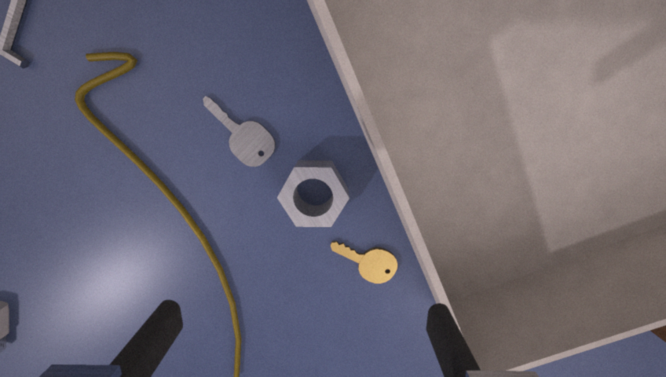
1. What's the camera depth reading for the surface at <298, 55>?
0.182m.
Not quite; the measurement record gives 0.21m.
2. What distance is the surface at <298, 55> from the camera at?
I'll go with the given 0.21m.
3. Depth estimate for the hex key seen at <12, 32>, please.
0.204m from the camera.
